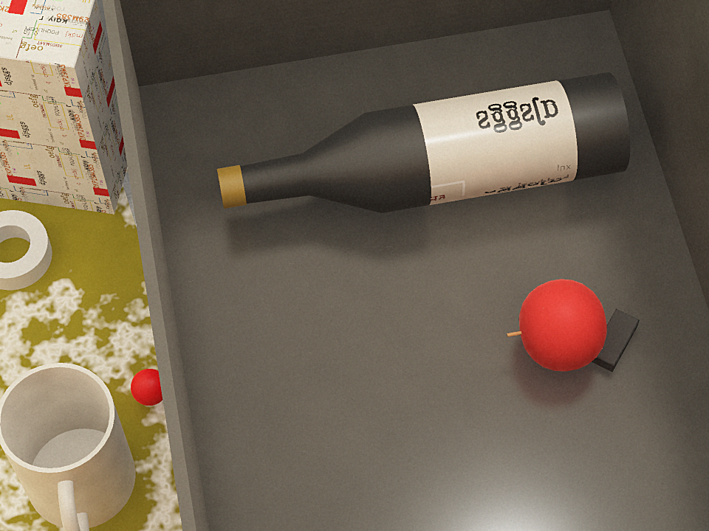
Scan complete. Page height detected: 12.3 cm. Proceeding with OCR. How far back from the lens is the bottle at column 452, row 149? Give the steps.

Physical span ≈ 7.5 cm
Edge pixels: (415, 104), (432, 204)
Span in pixels = √((432 − 415)² + (204 − 104)²) = 101 px
Focal length ≈ 1650 px
Depth = focal length × physical span / span in pixels = 1650 × 7.5 / 101 = 122.5 cm
